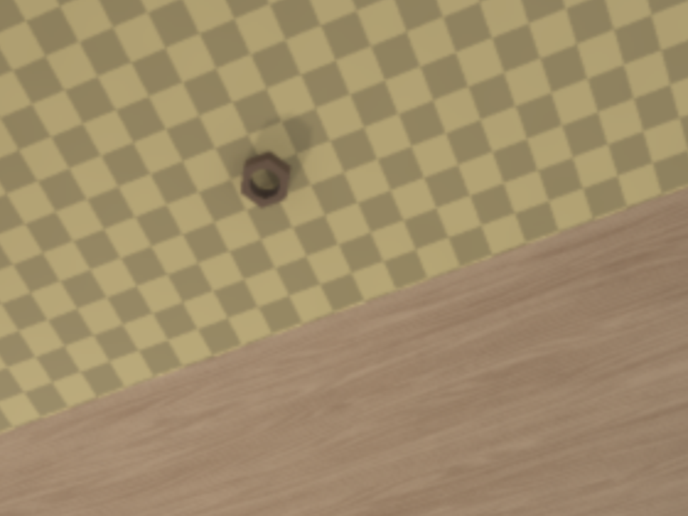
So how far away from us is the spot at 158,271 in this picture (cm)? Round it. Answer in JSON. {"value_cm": 41}
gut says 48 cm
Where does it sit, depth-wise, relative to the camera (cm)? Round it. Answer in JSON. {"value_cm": 41}
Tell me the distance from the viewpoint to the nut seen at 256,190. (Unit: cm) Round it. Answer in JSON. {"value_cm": 39}
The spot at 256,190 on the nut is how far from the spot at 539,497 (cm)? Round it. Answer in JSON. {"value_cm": 113}
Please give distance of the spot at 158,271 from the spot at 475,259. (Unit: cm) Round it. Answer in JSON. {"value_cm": 14}
